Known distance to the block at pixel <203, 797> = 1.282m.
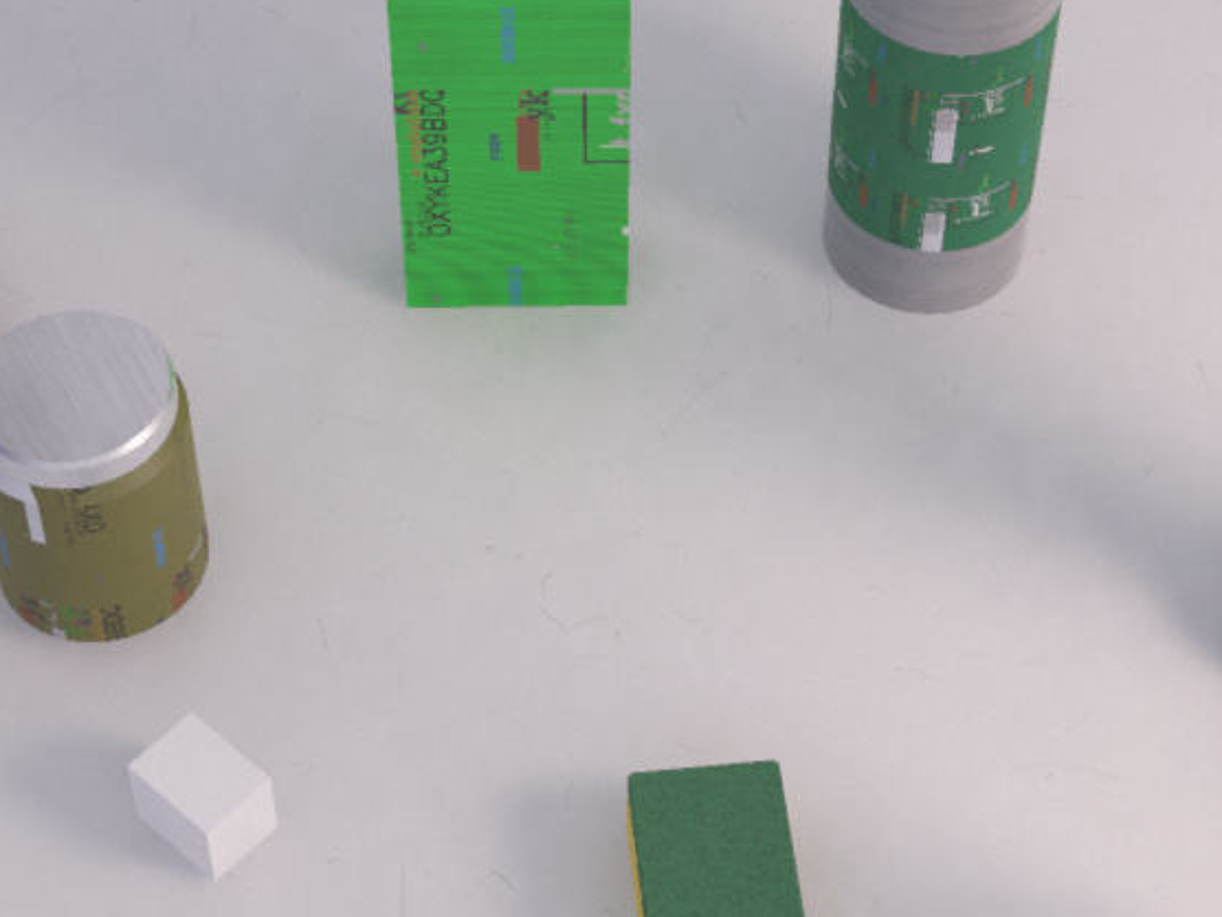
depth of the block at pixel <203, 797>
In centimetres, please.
128.2

